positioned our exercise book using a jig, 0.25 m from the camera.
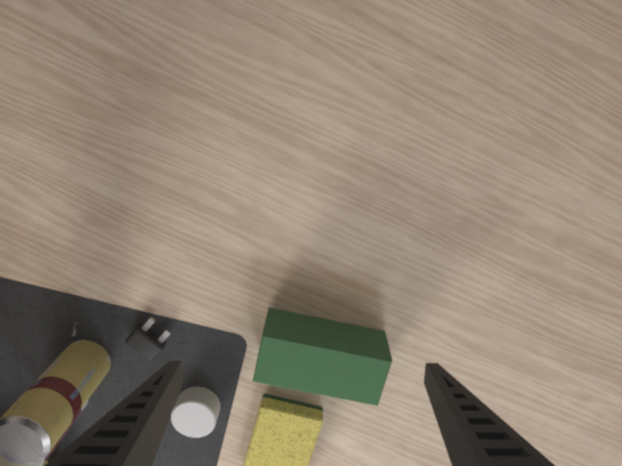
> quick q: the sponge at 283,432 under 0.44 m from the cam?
No.
